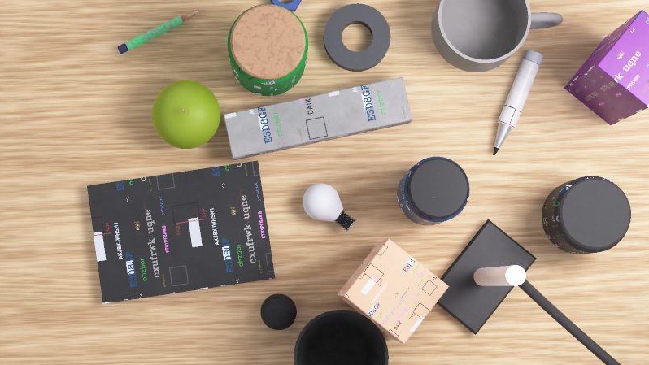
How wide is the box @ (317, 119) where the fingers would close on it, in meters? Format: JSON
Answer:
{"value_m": 0.05}
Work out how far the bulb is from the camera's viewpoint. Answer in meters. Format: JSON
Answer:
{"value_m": 1.85}
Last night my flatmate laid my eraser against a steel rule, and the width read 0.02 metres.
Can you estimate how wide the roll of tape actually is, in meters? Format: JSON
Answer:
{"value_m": 0.07}
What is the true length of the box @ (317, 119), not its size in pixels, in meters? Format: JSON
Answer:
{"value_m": 0.18}
